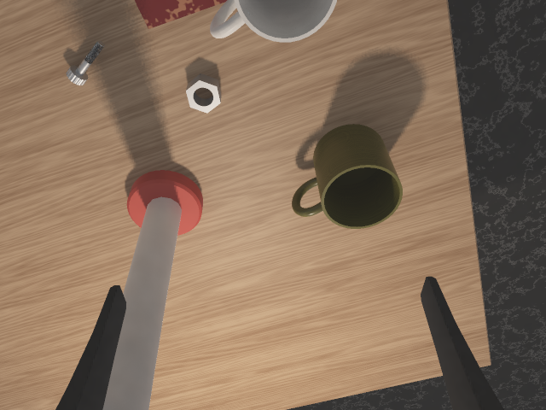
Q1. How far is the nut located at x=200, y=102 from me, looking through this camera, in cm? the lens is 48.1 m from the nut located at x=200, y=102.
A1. I think there's been a mix-up: it looks like 48.1 cm, not 48.1 m.

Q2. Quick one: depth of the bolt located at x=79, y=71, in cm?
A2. 45.1 cm

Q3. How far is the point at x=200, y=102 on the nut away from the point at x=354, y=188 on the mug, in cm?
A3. 20.9 cm

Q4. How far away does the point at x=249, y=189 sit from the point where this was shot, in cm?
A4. 56.7 cm

